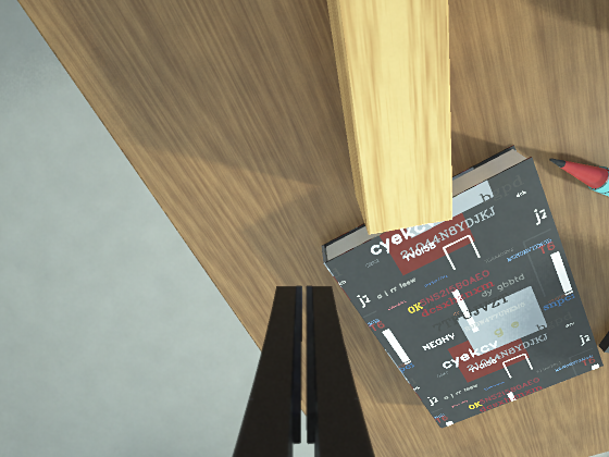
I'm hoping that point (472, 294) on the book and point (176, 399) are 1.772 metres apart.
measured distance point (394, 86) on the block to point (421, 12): 0.031 metres
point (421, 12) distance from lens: 0.169 metres
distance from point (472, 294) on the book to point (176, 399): 1.293 metres
